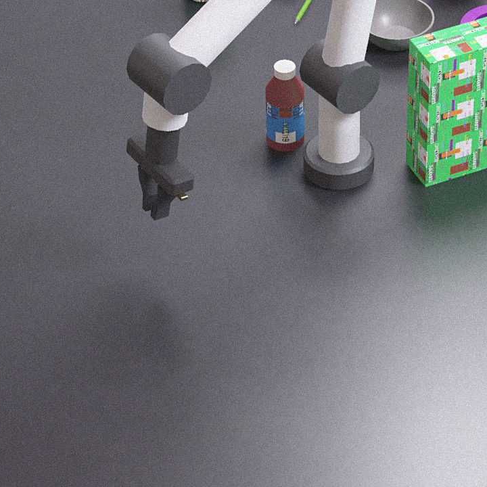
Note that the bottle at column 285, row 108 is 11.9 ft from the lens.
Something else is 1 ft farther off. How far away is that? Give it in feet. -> 12.9
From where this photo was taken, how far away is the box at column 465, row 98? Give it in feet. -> 11.6
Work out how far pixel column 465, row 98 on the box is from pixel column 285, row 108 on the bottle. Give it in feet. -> 0.9
